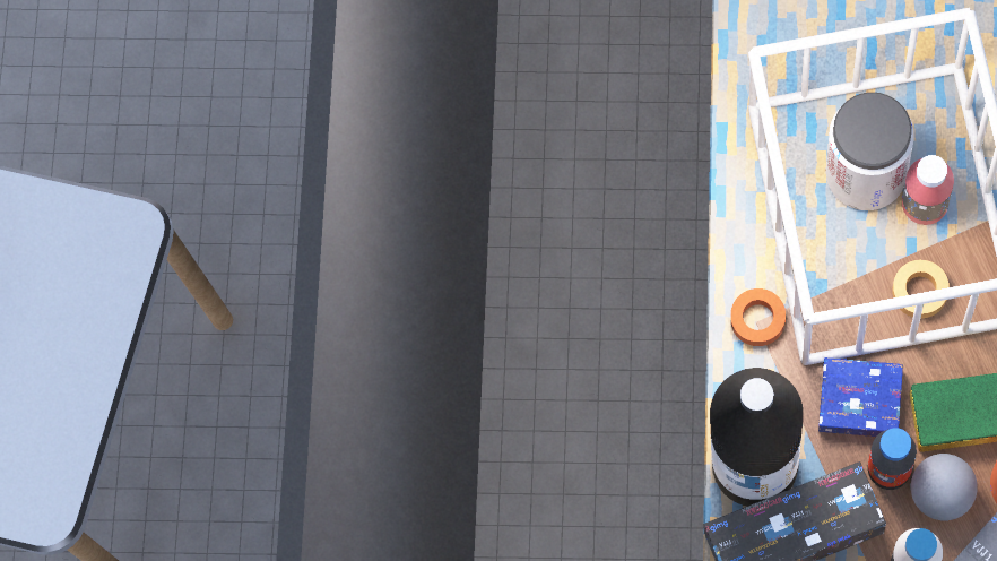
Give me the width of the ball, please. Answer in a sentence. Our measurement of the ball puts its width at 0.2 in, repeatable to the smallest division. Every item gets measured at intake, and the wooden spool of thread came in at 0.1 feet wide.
0.2 in can't be right. It looks like about 0.2 feet.
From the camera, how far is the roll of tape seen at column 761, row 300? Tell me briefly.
Looks like 9.3 feet.
